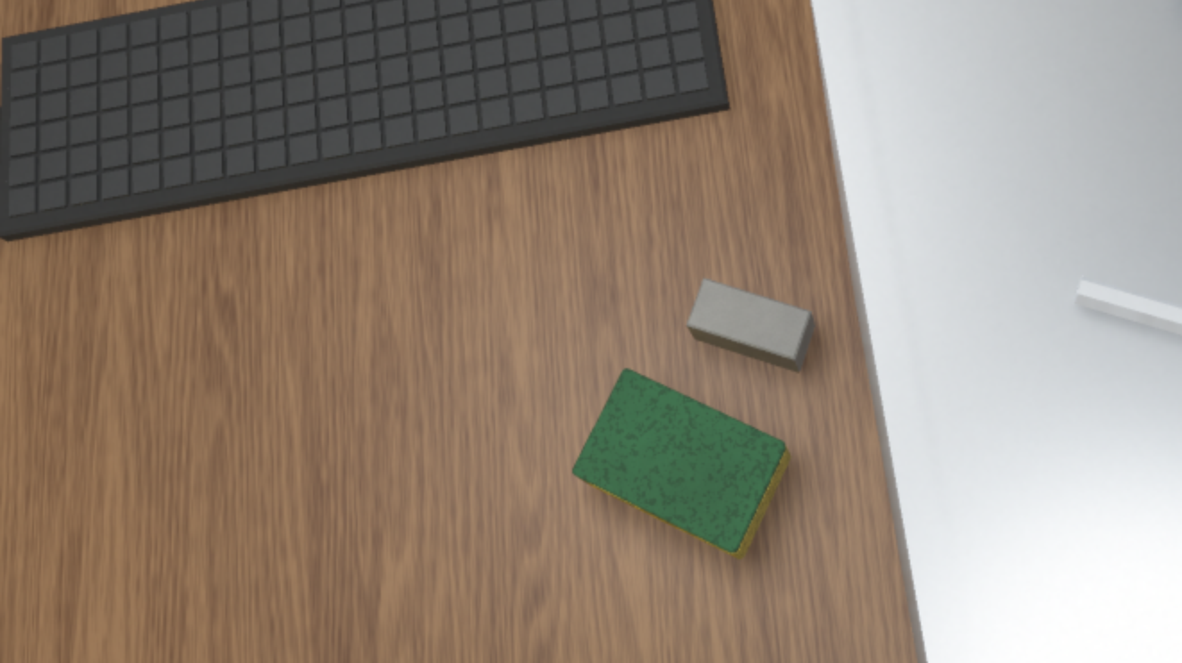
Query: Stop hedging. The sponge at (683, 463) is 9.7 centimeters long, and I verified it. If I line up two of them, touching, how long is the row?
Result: 19.4 centimeters
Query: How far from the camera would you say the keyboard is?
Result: About 86.4 centimeters
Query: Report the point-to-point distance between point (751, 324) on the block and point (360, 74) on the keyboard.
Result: About 28.2 centimeters
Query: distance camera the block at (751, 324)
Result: About 76.8 centimeters
